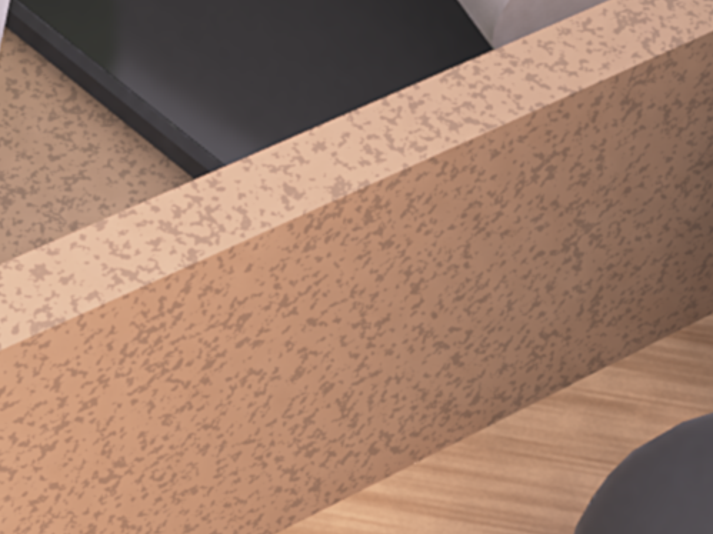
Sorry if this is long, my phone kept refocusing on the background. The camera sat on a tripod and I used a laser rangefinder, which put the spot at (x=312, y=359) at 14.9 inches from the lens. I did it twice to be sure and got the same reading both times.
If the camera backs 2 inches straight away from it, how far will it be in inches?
16.9 inches.

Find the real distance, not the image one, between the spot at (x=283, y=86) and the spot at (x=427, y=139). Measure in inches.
4 inches.

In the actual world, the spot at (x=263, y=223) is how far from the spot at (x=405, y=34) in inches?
5.1 inches.

